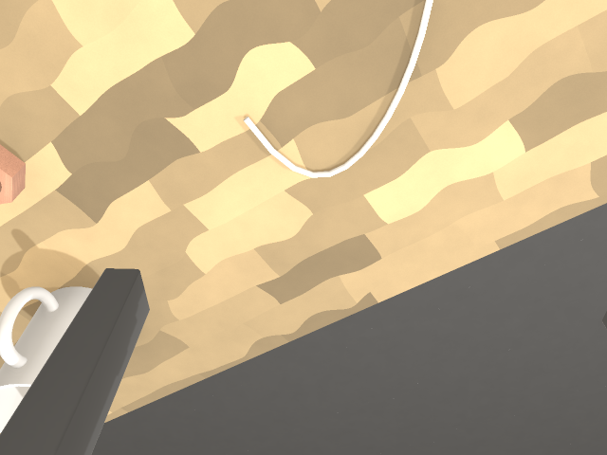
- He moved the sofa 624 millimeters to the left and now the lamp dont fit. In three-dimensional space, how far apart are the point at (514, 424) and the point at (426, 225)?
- 1903 millimeters
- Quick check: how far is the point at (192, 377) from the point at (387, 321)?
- 1210 millimeters
